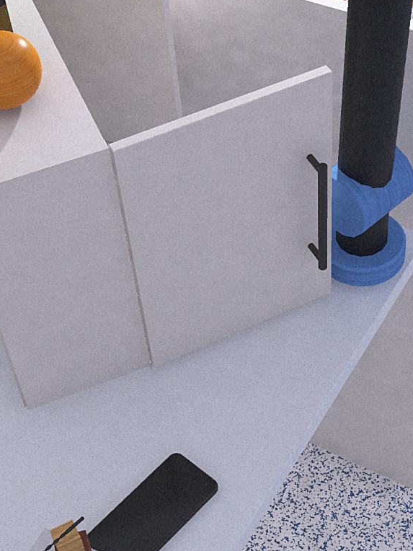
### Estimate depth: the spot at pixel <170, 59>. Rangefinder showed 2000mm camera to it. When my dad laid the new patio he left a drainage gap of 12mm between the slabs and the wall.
2000mm.

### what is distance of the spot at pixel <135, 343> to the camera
1814mm.

